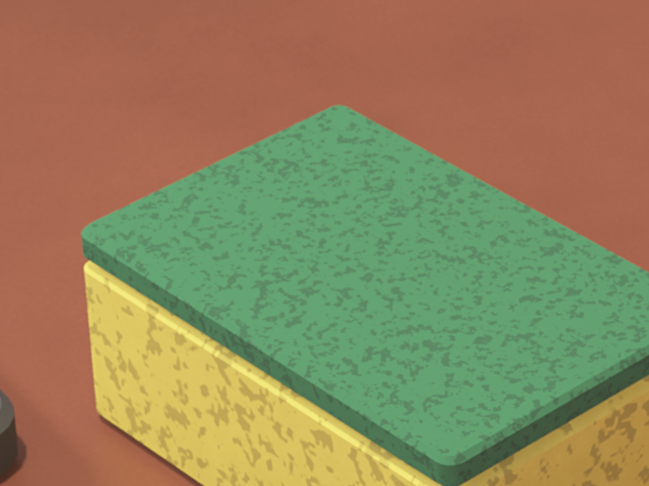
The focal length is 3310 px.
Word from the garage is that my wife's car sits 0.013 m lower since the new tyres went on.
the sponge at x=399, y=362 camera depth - 0.523 m
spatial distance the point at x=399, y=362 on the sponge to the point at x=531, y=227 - 0.044 m
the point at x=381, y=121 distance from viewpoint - 0.661 m
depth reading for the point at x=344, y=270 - 0.545 m
